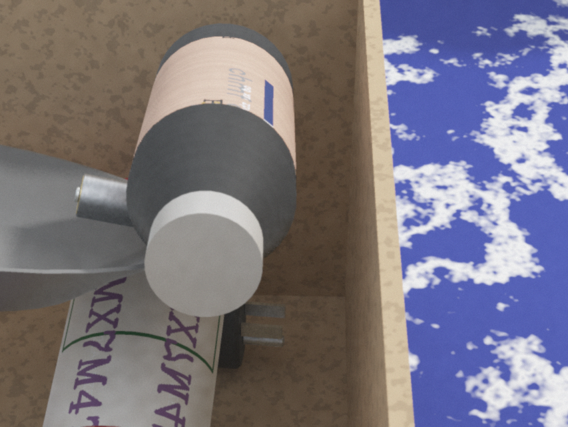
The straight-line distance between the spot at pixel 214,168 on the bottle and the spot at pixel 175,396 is 108 mm.
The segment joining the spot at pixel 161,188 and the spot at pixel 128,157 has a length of 176 mm.
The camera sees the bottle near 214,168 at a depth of 314 mm.
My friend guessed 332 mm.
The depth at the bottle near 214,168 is 314 mm.
